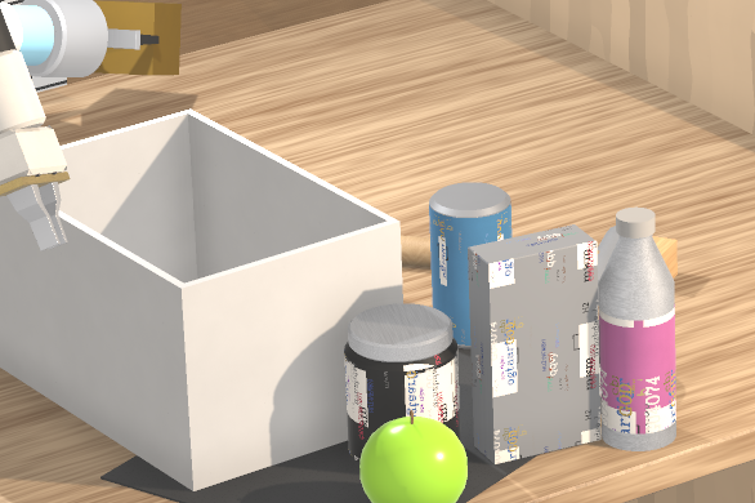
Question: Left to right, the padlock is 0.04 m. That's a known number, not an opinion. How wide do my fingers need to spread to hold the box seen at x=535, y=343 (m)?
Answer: 0.1 m

